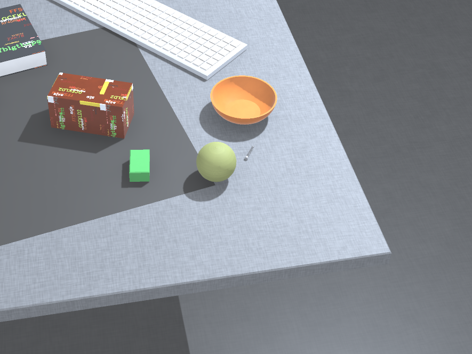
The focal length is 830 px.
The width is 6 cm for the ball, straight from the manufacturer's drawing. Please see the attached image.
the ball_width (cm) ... 6
